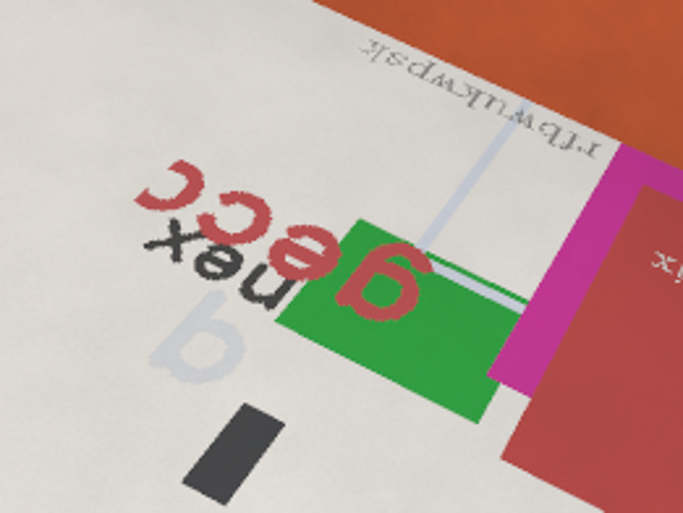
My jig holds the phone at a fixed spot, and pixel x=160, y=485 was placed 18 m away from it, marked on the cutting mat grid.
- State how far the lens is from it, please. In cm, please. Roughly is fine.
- It looks closer to 18 centimeters, so I'd double-check that 18 m.
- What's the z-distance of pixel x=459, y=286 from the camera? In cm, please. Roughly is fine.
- approx. 22 centimeters
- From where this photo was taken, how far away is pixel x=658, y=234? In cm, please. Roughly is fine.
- approx. 23 centimeters
